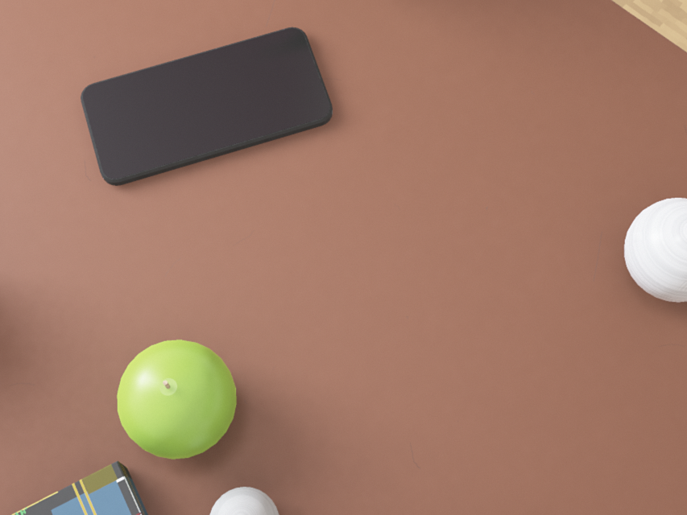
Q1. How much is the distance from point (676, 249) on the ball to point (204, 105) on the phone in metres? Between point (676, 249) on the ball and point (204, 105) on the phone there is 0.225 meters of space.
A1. It comes to 0.225 meters.

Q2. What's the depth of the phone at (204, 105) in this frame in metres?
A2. It's 0.488 meters away.

